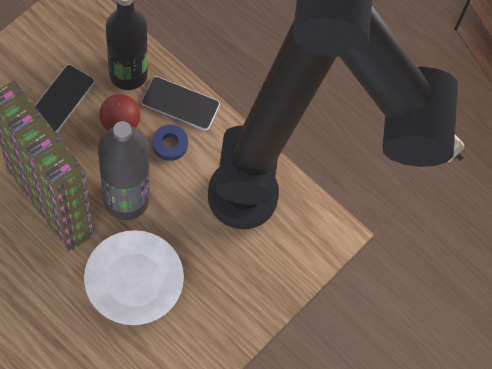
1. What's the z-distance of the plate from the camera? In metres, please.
2.27 m
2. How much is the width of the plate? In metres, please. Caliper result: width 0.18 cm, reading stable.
I think there's been a mix-up: it looks like 0.18 m, not 0.18 cm.
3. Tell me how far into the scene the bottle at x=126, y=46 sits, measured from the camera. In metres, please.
2.26 m
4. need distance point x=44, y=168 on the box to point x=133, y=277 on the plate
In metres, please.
0.35 m
